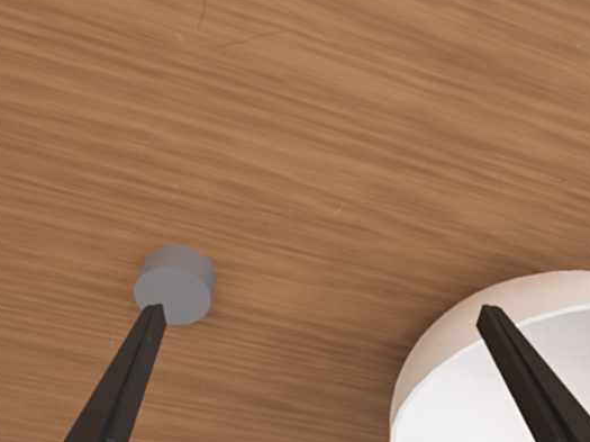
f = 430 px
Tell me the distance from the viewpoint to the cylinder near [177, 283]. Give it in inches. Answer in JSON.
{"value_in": 9.5}
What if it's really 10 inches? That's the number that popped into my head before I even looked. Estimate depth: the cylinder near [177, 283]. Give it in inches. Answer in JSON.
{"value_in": 9.5}
